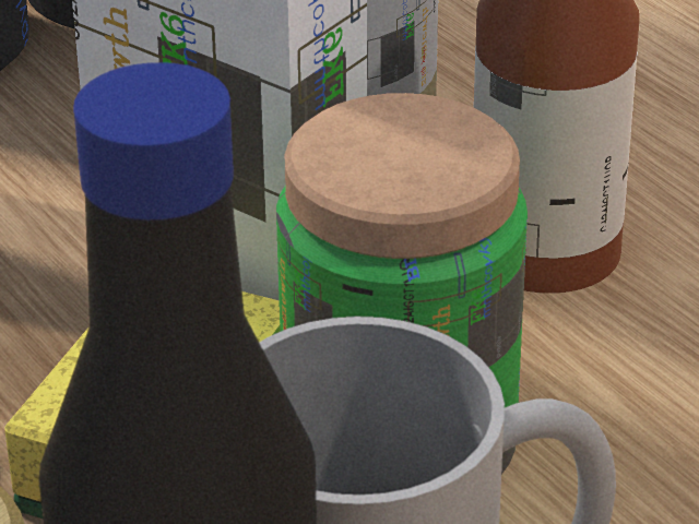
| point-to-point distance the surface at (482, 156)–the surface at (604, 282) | 15.1 centimetres |
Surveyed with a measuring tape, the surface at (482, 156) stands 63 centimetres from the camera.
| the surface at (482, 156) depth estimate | 63 centimetres |
